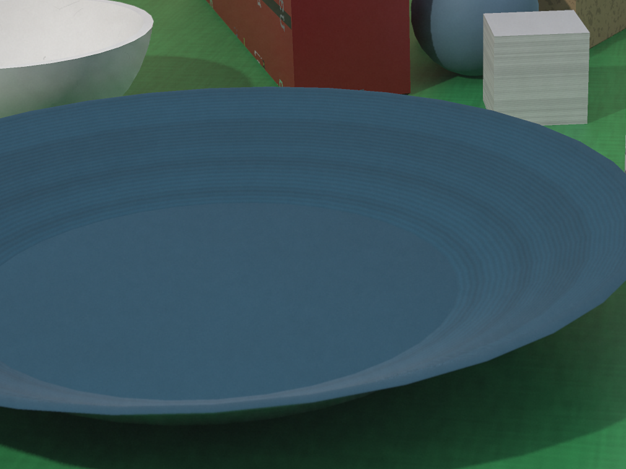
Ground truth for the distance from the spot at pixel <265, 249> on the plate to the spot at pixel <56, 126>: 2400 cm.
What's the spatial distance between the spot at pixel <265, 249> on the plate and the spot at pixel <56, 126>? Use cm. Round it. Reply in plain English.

2400 cm can't be right. It looks like about 8 cm.

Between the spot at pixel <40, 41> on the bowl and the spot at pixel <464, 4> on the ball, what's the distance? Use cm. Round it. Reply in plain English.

Somewhere around 14 cm.

